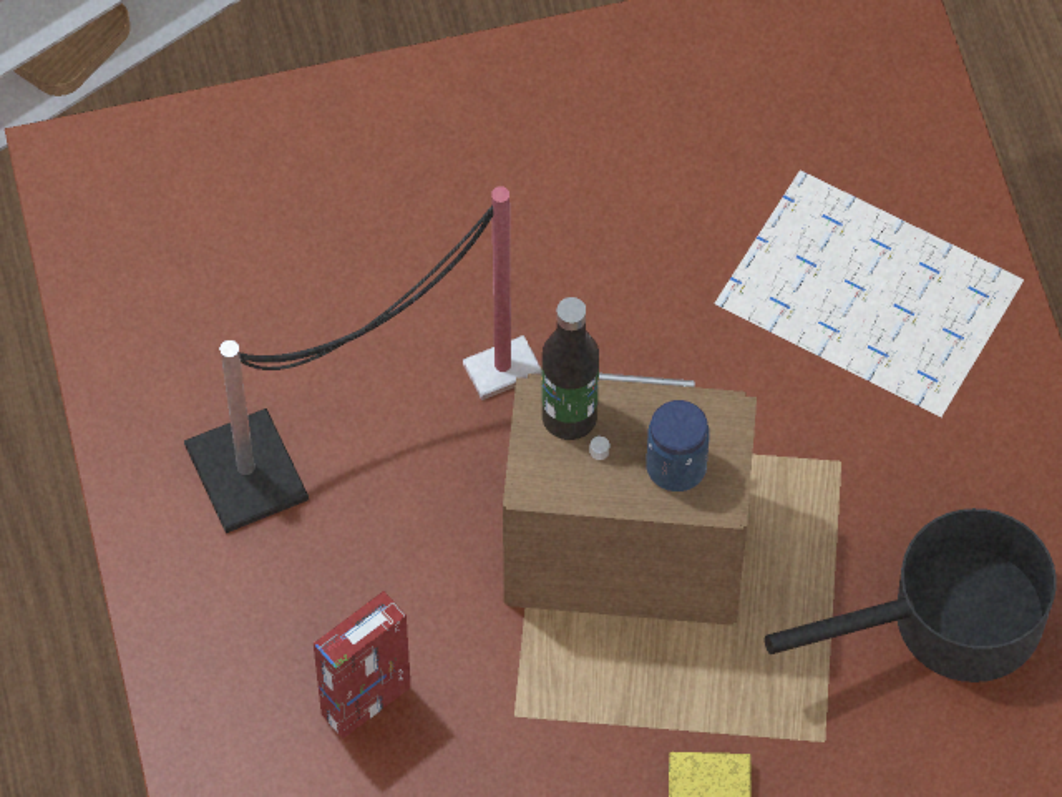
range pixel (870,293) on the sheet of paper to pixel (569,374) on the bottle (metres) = 0.61
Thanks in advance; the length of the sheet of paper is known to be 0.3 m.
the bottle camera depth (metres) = 4.19
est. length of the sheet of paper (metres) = 0.3
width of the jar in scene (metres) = 0.06
